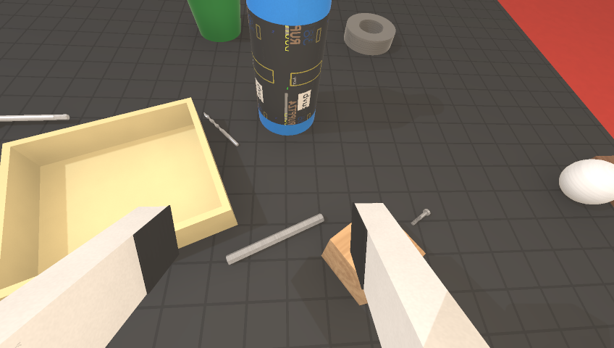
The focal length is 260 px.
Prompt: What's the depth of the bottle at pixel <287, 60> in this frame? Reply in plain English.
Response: 180 mm.

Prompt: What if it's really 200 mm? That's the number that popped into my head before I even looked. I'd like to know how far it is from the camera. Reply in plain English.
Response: Roughly 180 mm.

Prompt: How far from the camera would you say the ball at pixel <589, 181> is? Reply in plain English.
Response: The camera is 213 mm from the ball at pixel <589, 181>.

